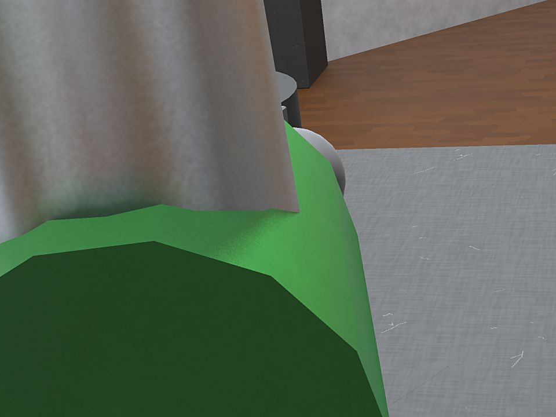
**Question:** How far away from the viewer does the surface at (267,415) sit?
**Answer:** 245 mm

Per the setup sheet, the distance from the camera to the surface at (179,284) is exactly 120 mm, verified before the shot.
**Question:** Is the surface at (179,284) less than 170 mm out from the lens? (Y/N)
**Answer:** Y

